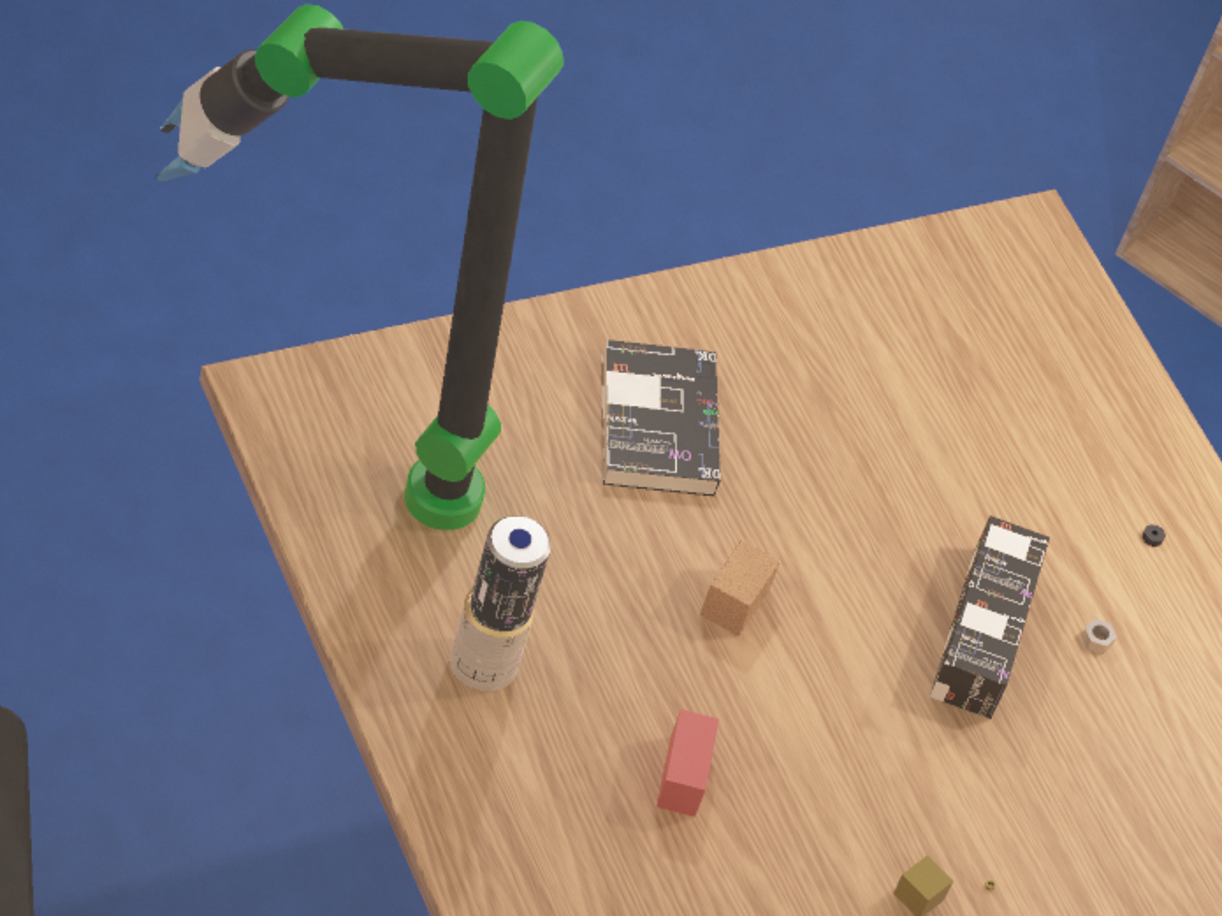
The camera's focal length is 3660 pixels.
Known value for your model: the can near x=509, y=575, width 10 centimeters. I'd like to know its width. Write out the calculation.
Physical size: about 10.0 cm (as stated)
Answer: 10.0 cm
